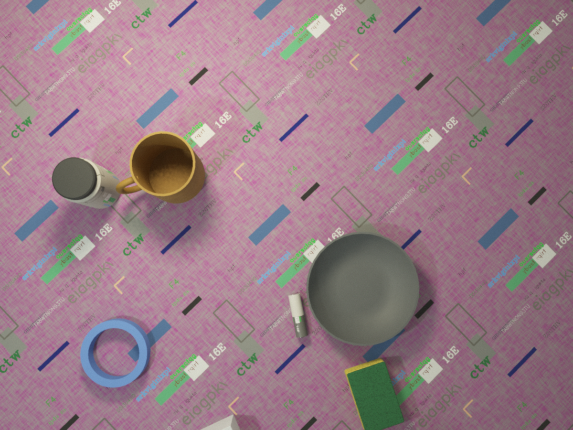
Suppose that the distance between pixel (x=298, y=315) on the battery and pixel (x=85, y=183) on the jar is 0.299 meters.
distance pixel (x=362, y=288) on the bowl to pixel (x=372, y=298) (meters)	0.018
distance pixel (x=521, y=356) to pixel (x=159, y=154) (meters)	0.535
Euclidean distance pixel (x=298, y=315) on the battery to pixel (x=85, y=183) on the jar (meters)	0.299
